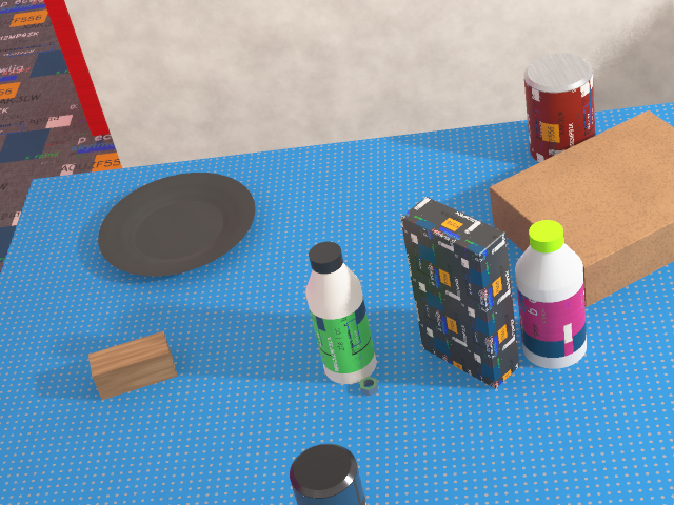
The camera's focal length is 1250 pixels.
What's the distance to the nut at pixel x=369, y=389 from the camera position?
approx. 1.187 meters
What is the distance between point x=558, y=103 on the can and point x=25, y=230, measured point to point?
approx. 0.637 meters
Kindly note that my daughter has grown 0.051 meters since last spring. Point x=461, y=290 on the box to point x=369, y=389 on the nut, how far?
approx. 0.144 meters
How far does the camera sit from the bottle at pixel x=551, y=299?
approx. 1.121 meters
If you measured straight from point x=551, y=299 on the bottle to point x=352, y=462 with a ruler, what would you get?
approx. 0.269 meters
